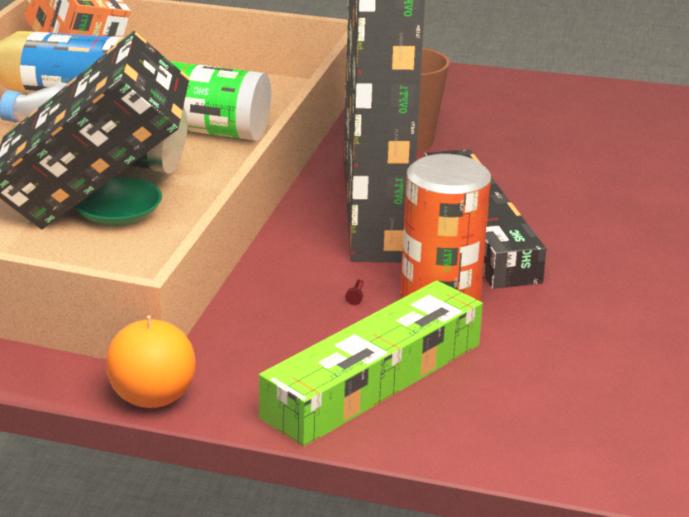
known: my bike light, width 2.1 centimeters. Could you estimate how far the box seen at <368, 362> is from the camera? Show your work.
True size ≈ 5.9 cm
Edges: (350, 326), (390, 396)
Size in pixels = sqrt((390 - 350)^2 + (396 - 326)^2) = 81 px
Focal length ≈ 1440 px
Distance from the camera = focal length * true size / size in pixels = 1440 * 5.9 / 81 = 104.9 cm
